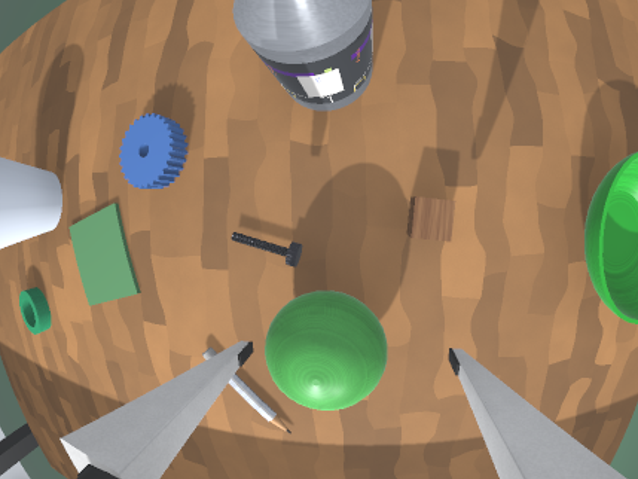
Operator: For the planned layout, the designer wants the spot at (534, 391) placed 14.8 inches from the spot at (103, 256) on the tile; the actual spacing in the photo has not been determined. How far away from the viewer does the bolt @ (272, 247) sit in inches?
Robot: 7.4
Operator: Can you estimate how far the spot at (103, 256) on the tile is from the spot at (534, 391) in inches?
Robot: 14.1
